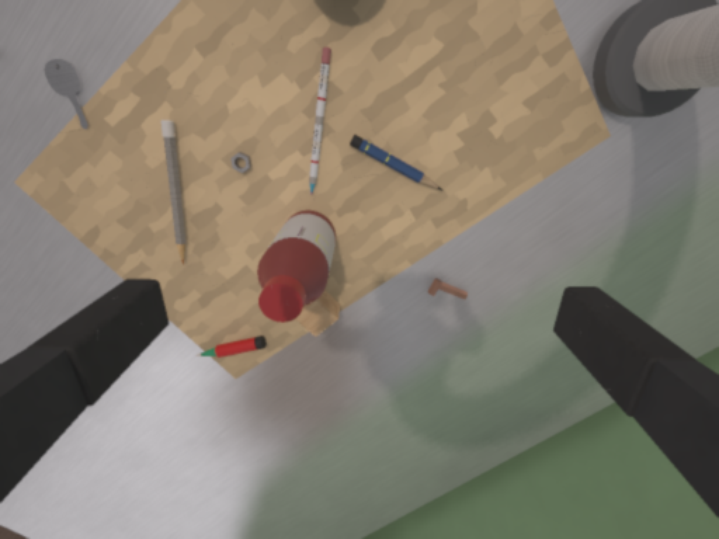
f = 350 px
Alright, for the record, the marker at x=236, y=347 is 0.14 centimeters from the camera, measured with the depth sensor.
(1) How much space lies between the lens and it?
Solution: That 0.14 centimeters doesn't fit this picture. I'd estimate 40.6 centimeters.
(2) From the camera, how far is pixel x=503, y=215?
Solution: 35.4 centimeters
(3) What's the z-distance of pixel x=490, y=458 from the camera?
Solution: 49.9 centimeters
